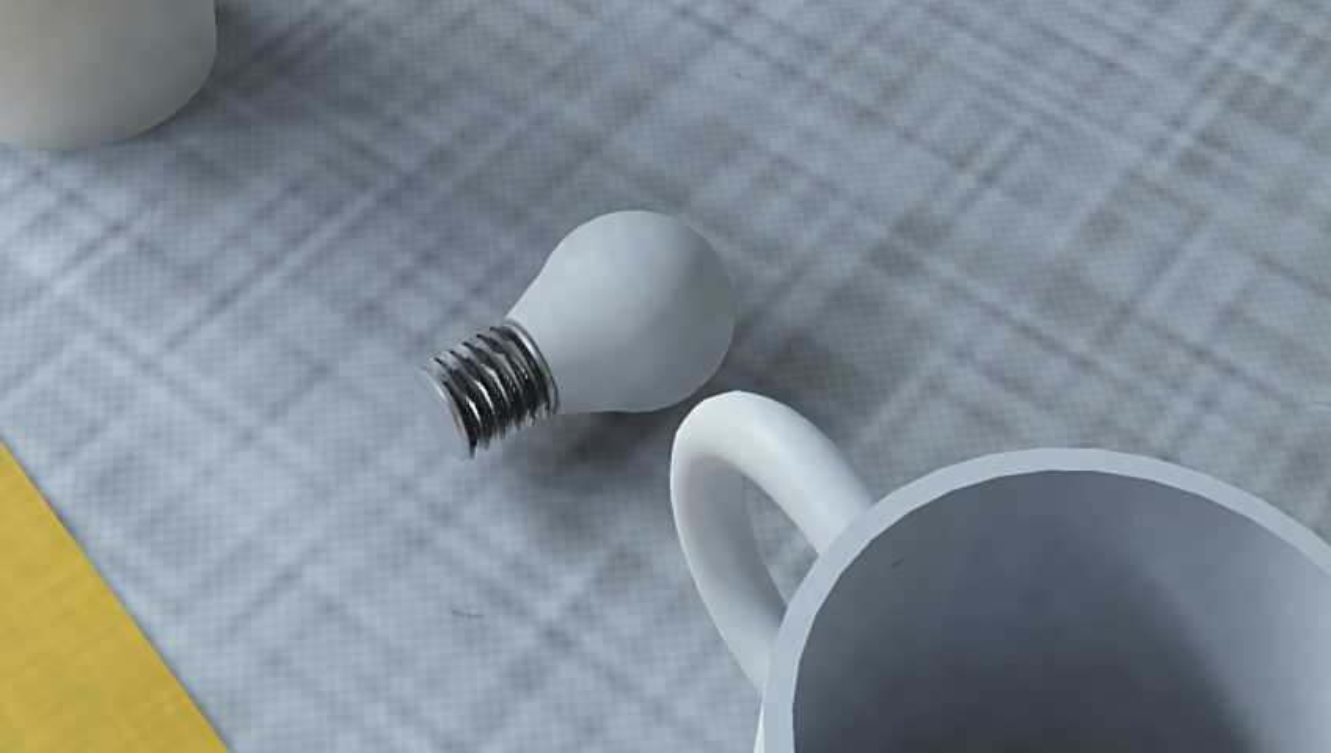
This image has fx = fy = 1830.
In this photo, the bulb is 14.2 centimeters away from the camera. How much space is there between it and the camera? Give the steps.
Depth ≈ 14.2 cm (as stated)
There's nothing to calculate: the depth is 14.2 cm.
